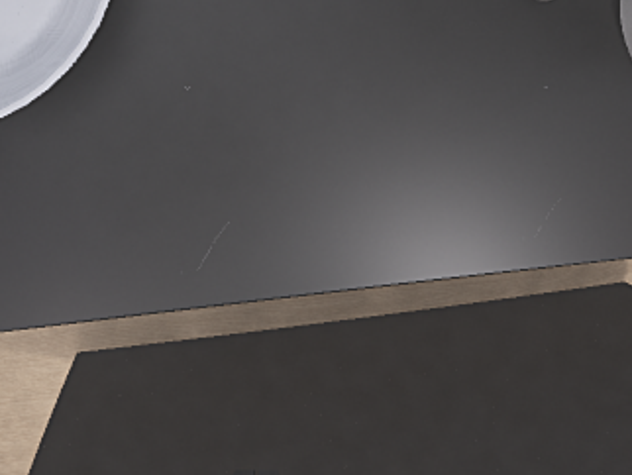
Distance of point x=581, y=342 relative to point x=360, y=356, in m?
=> 0.438 m
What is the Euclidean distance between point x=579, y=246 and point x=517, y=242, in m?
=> 0.052 m
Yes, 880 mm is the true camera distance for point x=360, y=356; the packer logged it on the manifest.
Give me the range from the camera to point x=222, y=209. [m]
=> 0.245 m
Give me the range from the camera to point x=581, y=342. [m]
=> 0.883 m
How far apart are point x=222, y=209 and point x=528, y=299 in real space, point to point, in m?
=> 1.017 m
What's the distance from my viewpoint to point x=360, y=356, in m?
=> 0.88 m
